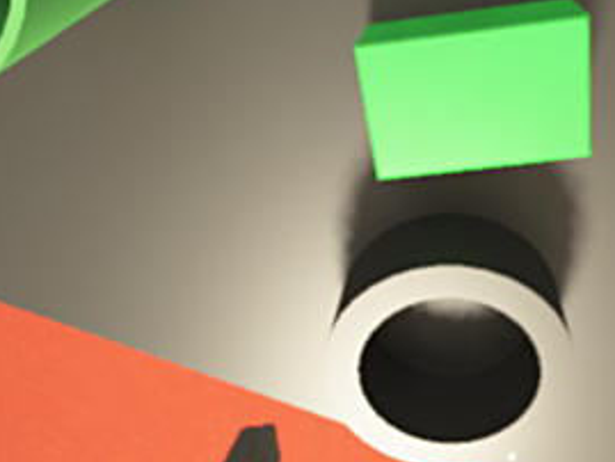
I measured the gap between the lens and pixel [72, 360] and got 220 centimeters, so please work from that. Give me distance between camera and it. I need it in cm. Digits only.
220

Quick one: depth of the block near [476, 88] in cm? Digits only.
30.2

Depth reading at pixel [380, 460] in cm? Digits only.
217.2

